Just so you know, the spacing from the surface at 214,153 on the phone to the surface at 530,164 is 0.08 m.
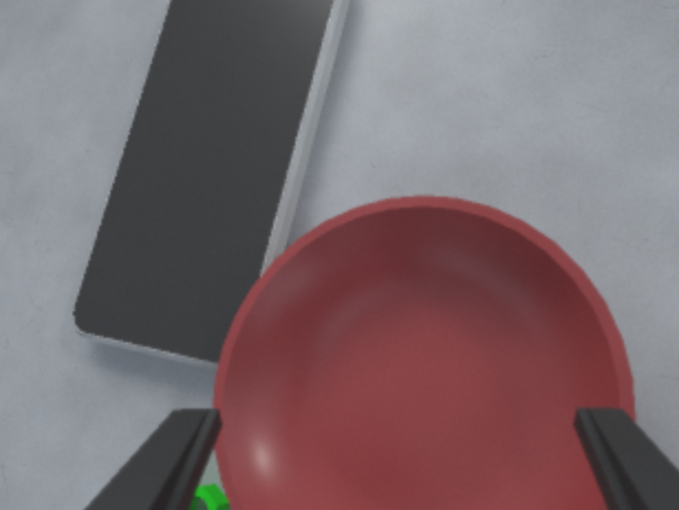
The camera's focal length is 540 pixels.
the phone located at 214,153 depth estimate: 0.15 m
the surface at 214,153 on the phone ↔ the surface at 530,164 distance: 0.08 m
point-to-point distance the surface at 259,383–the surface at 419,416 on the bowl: 0.04 m
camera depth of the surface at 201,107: 0.15 m
